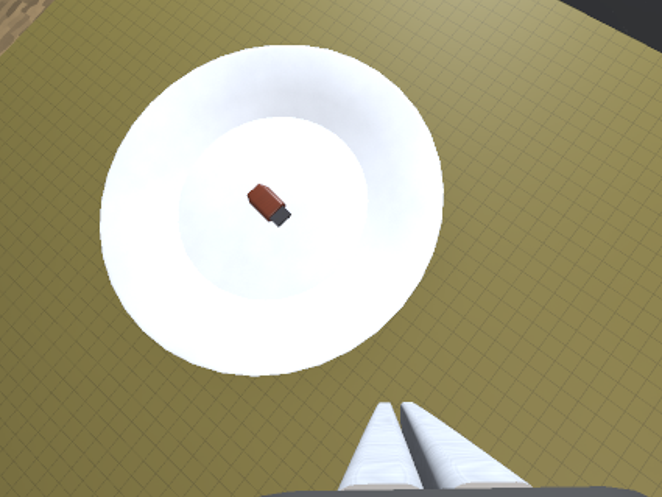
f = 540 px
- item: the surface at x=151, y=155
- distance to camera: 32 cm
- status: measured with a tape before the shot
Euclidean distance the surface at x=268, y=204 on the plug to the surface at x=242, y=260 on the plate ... 3.4 cm
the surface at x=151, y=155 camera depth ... 32 cm
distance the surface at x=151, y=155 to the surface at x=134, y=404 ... 14.1 cm
